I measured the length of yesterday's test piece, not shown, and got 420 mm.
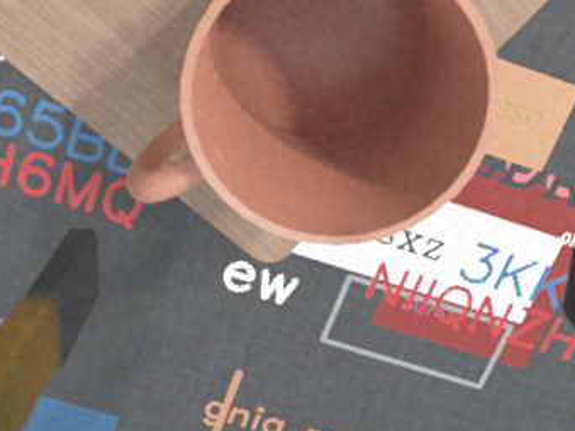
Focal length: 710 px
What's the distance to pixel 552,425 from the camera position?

372 mm

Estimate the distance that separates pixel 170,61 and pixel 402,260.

137 mm

